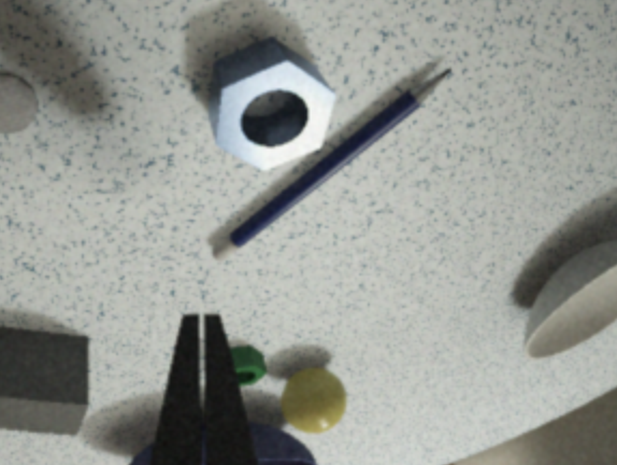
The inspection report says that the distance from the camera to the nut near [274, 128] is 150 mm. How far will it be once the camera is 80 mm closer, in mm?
70 mm.

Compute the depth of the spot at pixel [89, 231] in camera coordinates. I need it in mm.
169 mm.

